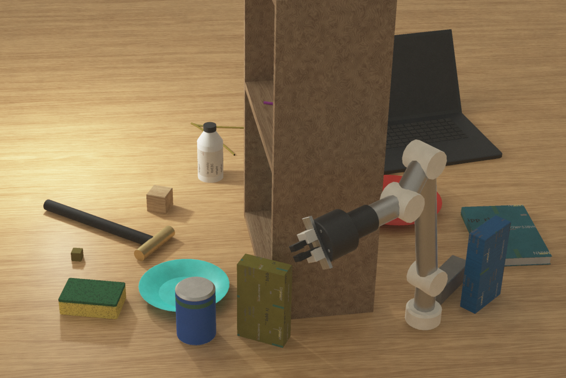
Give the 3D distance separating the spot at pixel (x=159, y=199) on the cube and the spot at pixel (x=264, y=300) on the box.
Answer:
0.51 m
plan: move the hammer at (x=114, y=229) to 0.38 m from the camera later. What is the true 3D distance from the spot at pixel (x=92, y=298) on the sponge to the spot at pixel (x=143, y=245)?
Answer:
0.21 m
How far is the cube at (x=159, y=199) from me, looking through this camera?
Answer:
2.37 m
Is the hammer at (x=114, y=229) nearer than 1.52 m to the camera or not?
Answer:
no
